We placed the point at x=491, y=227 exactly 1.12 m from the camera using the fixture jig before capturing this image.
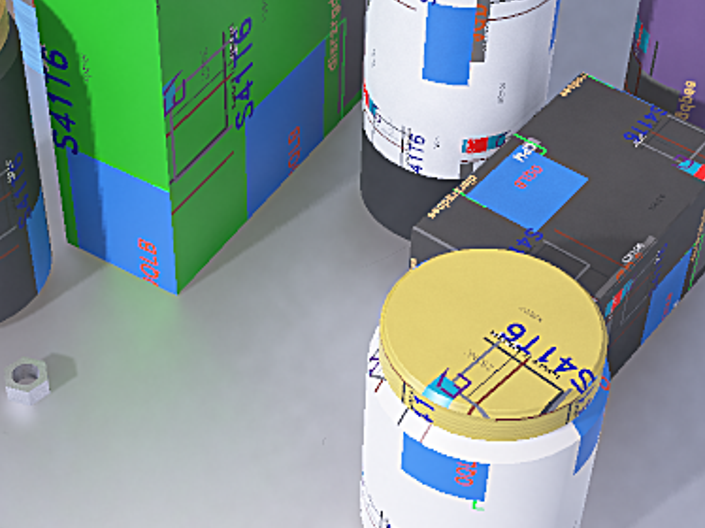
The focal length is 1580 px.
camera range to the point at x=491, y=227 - 1.12 m
